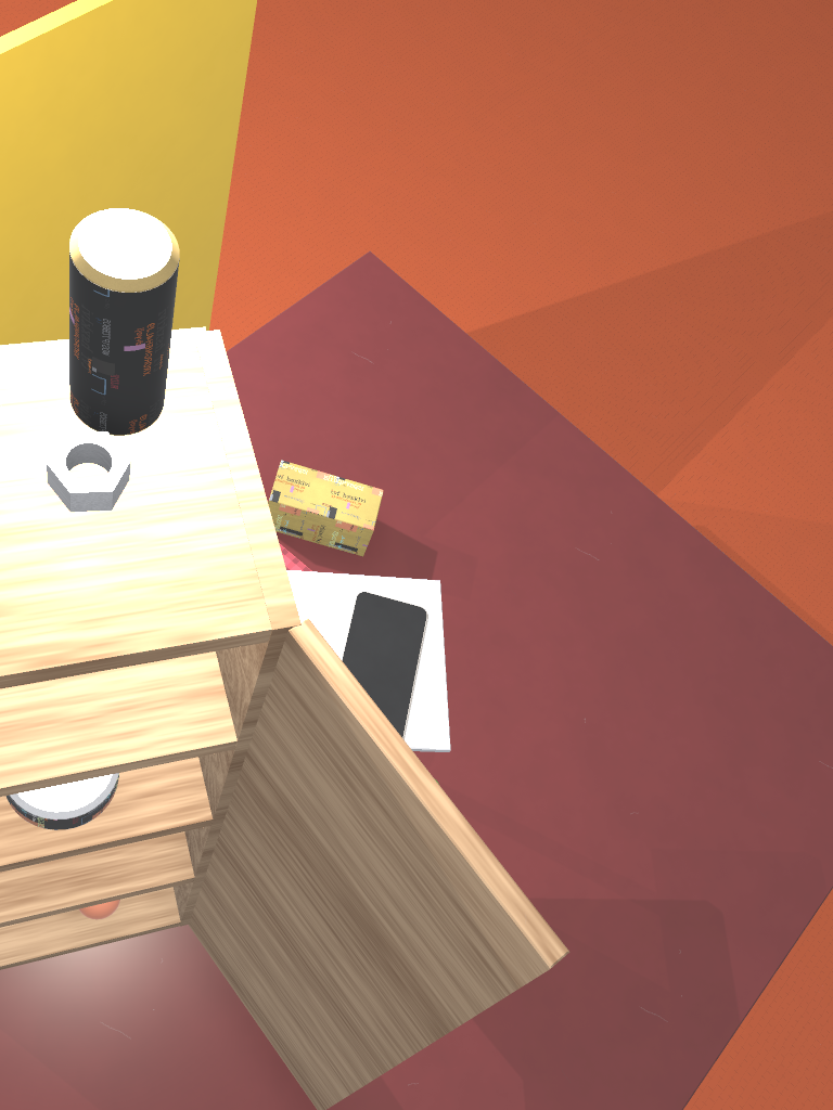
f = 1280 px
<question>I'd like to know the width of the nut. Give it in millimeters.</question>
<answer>43</answer>
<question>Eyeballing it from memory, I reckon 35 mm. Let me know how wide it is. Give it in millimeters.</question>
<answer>43</answer>
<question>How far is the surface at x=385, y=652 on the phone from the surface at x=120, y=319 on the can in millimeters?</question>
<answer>658</answer>
